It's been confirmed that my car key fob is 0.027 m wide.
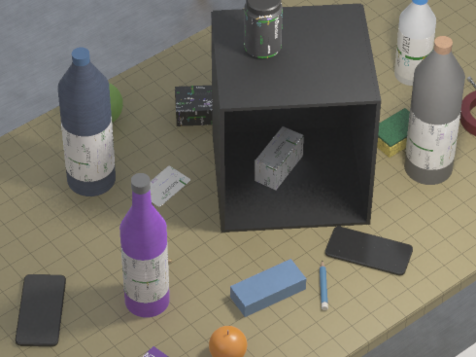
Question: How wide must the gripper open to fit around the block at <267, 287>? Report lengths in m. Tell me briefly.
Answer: Something like 0.06 m.

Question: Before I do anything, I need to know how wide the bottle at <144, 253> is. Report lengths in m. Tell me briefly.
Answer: Around 0.07 m across.

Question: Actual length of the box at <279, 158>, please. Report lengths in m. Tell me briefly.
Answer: Looks like 0.11 m.

